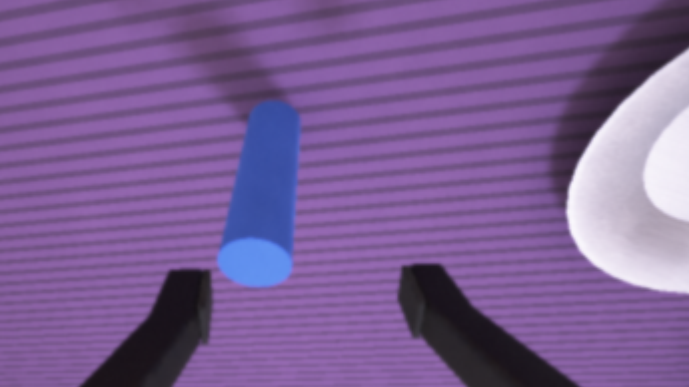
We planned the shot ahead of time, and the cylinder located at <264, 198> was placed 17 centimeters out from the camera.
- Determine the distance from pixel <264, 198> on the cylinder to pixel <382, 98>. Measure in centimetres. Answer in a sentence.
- I get 8 centimeters.
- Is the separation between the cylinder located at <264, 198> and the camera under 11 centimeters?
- No.
